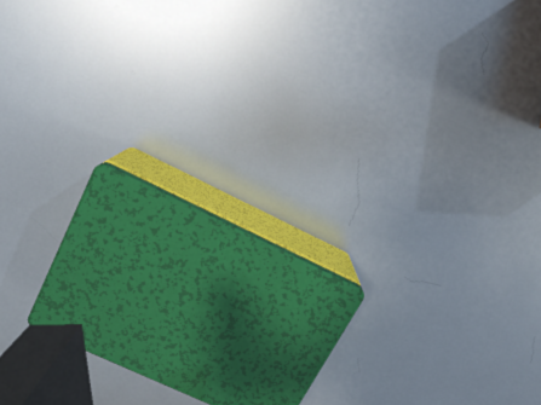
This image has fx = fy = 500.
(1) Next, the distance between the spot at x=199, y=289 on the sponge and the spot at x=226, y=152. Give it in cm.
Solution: The segment joining the spot at x=199, y=289 on the sponge and the spot at x=226, y=152 has a length of 5.7 centimetres.
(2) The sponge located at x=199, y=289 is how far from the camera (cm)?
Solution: The sponge located at x=199, y=289 is at a depth of 17.6 centimetres.
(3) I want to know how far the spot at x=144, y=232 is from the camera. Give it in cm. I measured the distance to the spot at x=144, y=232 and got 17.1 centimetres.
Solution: The spot at x=144, y=232 is at a depth of 17.1 centimetres.
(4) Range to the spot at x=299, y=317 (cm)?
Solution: The depth of the spot at x=299, y=317 is 17.9 centimetres.
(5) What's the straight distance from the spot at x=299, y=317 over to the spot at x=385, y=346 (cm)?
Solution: The straight-line distance between the spot at x=299, y=317 and the spot at x=385, y=346 is 6.6 centimetres.
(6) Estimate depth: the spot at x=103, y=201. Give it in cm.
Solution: Relative to the camera, the spot at x=103, y=201 sits at a depth of 16.8 centimetres.
